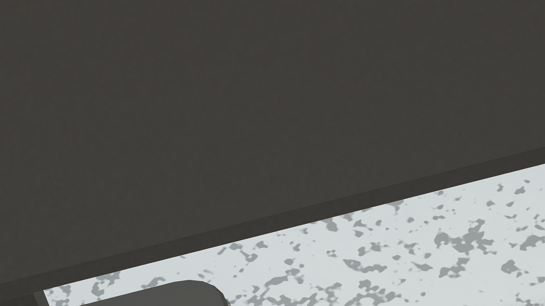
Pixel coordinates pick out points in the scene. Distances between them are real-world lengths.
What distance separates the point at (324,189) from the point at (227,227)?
around 48 mm
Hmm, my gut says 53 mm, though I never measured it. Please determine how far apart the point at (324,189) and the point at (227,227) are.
around 48 mm
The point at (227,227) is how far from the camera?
around 801 mm
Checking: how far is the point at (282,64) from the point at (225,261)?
around 236 mm
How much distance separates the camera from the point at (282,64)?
around 745 mm
